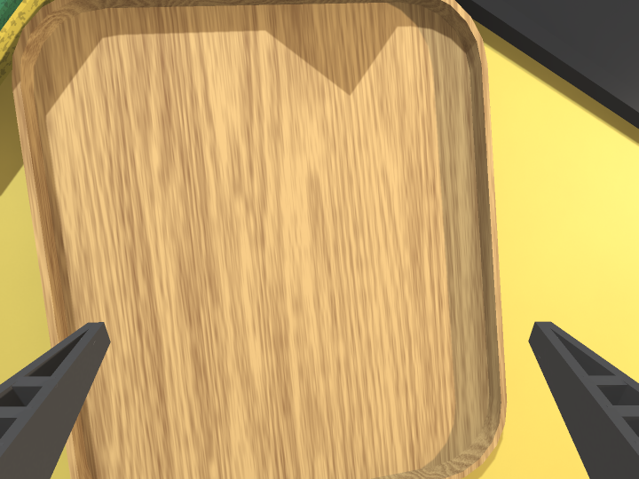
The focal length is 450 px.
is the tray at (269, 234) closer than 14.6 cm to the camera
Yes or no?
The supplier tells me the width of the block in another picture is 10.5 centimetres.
No
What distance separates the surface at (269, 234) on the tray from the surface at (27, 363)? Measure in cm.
11.7
